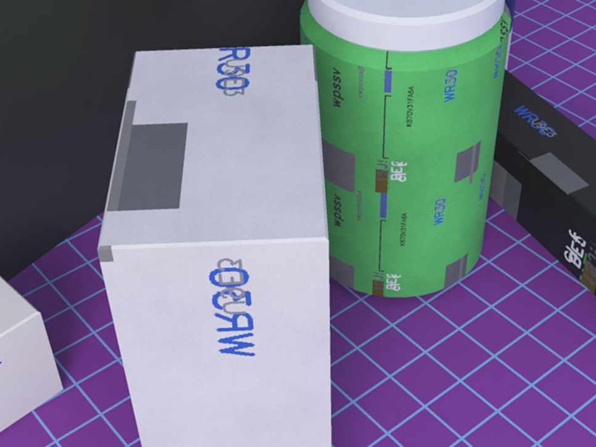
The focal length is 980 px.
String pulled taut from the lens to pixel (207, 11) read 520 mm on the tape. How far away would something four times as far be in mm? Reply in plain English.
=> That would be 2080 millimeters.
